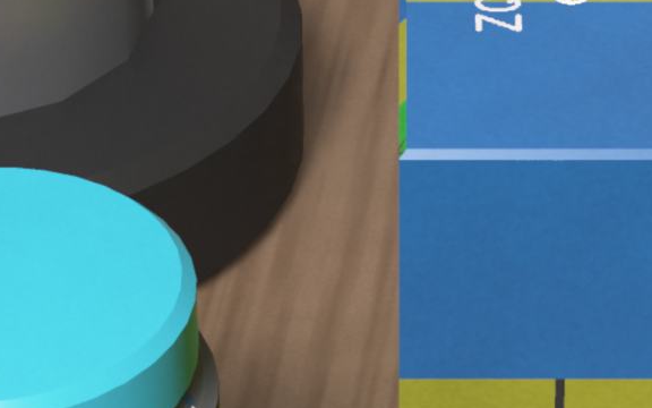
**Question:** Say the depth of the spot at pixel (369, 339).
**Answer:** 694 mm.

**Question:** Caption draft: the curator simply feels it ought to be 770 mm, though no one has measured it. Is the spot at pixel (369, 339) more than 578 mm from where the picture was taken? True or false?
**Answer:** True.

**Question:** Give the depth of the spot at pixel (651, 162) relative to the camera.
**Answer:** 374 mm.

